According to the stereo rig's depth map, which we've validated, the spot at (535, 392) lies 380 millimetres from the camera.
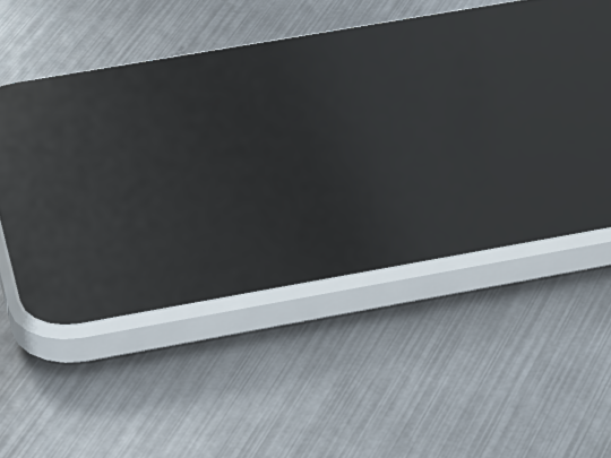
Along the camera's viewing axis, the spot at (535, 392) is 380 millimetres out.
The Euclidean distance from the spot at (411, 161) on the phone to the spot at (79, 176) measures 46 millimetres.
